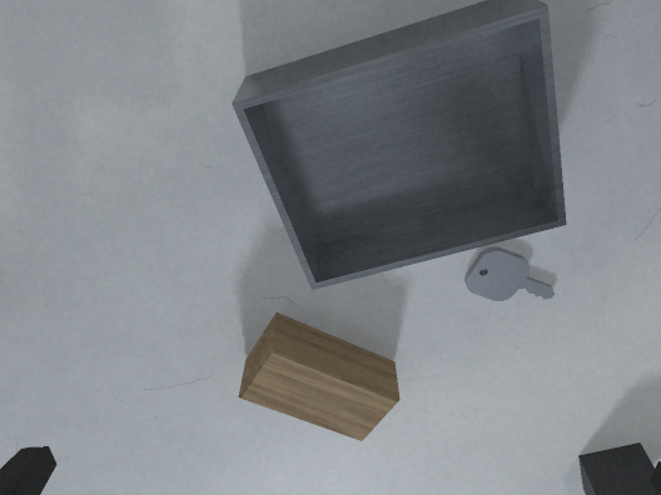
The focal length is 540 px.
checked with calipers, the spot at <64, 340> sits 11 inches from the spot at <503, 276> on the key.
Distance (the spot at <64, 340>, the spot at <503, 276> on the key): 11 inches.
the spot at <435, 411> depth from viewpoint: 15.3 inches.
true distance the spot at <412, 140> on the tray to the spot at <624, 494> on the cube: 12.3 inches.
